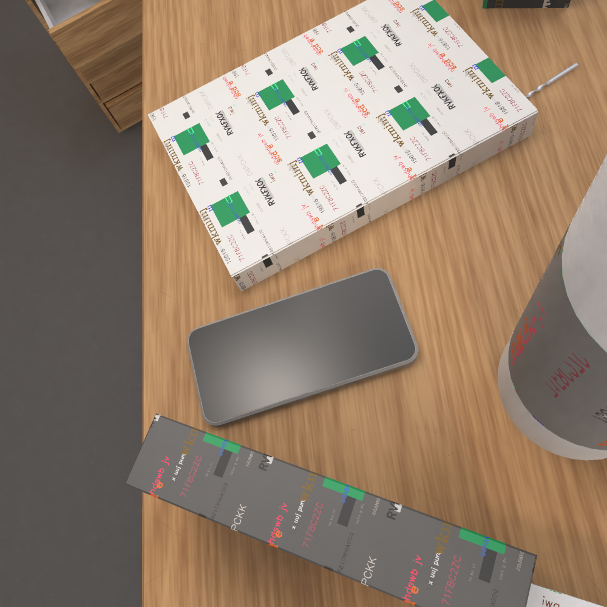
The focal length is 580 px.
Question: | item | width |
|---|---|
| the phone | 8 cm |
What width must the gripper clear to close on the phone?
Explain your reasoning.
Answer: Real size = 8.0 cm (given)
No estimate is needed, so the answer is 8.0 cm.
